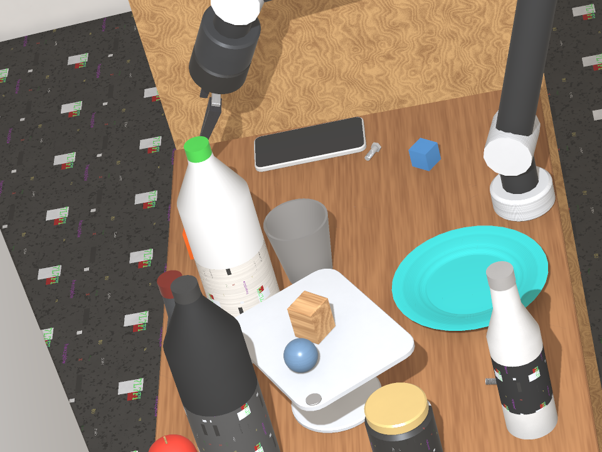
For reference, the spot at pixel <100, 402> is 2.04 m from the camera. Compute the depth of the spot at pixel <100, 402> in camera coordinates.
2.04 m
